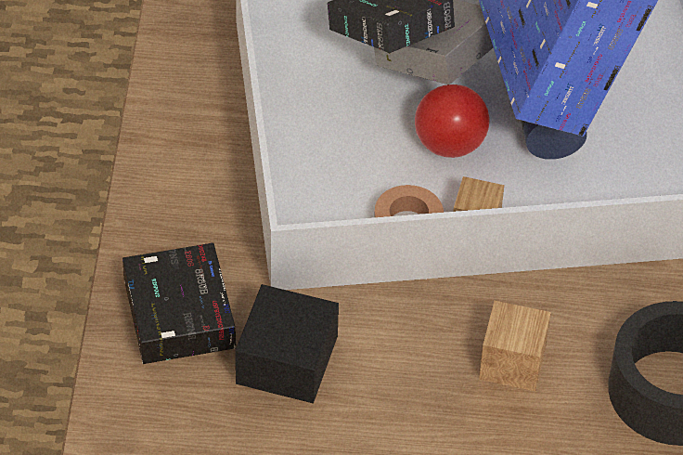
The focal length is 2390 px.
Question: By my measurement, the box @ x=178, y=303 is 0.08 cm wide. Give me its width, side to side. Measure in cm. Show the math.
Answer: 0.08 cm can't be right, so I'll go by the picture.
Depth ≈ 186.2 cm
Edges: (131, 311), (226, 294)
Span in the image = sqrt((226 - 131)^2 + (311 - 294)^2) = 97 px
True span = depth * span in the image / focal length = 186.2 * 97 / 2390 = 7.6 cm
